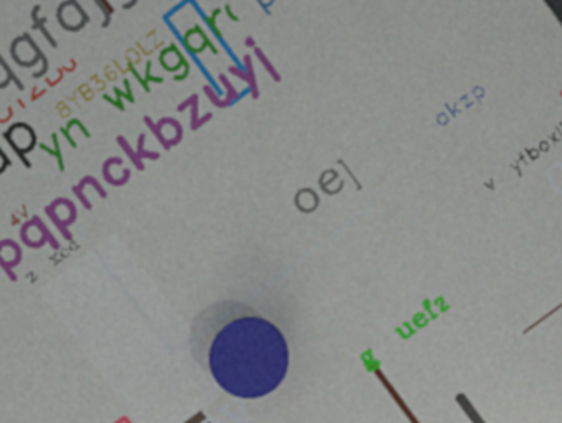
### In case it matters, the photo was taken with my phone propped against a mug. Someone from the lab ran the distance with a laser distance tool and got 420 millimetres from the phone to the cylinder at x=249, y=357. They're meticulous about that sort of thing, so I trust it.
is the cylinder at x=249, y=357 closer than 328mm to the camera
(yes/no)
no

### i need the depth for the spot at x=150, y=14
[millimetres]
469

